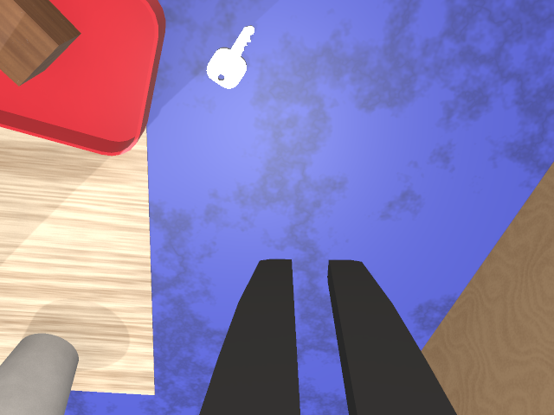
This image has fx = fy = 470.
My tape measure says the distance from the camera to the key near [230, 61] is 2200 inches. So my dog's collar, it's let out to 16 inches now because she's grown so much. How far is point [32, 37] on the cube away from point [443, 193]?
10.6 inches.
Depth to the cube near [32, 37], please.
9.4 inches.
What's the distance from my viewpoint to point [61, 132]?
11.5 inches.
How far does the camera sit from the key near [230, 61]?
2200 inches can't be right. It looks like about 11 inches.
